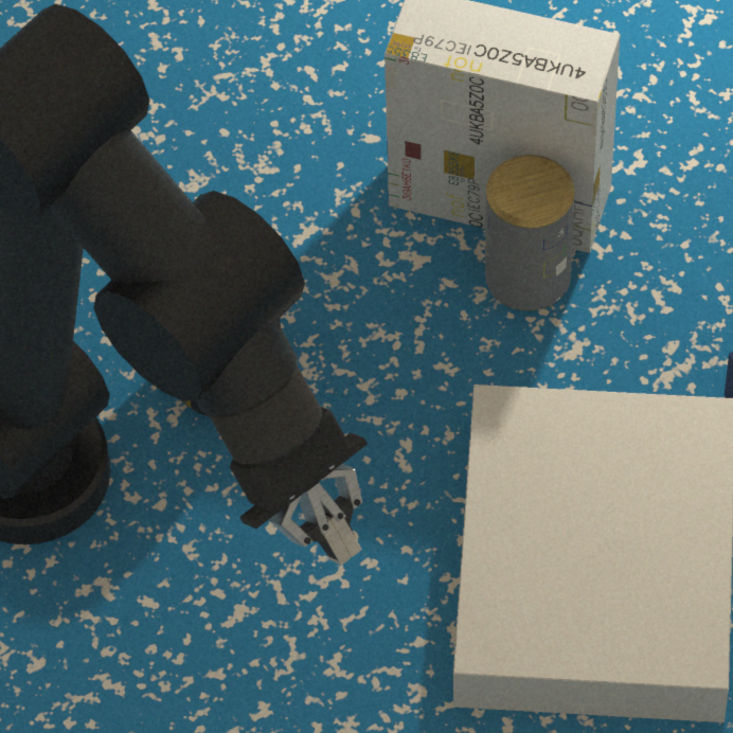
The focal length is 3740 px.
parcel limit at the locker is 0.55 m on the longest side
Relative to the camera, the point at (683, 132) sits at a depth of 2.96 m.
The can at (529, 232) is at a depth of 2.78 m.
